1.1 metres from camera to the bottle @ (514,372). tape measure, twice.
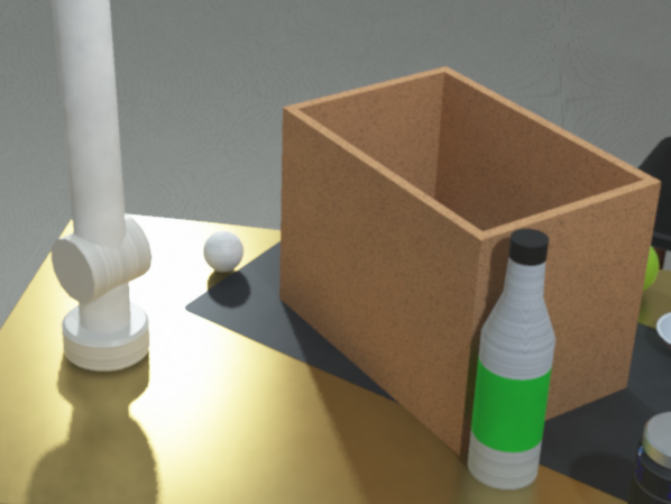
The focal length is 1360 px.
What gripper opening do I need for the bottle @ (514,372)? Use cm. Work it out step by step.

Depth = 110.0 cm (given)
Opposite edges: (479, 354), (551, 363)
Span in the image = √((551 − 479)² + (363 − 354)²) = 73 px
Real span = depth × span in the image / focal length = 110.0 × 73 / 1360 = 5.9 cm
